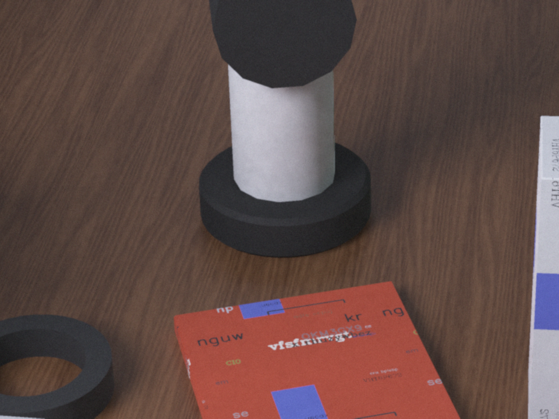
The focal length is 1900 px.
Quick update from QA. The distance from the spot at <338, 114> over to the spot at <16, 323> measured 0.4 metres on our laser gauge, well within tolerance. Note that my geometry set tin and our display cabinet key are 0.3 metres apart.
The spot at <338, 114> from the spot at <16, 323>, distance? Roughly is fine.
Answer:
0.4 metres
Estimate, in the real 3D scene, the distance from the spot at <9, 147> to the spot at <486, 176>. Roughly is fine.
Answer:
I get 0.4 metres.
